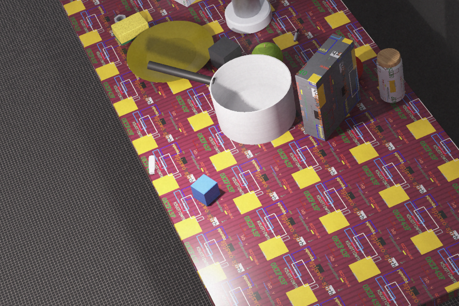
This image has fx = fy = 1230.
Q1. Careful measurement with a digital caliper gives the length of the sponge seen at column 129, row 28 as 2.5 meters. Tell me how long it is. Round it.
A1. That 2.5 meters doesn't fit this picture. I'd estimate 0.1 meters.

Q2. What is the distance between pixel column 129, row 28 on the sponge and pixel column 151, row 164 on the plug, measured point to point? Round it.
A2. Close to 0.5 meters.

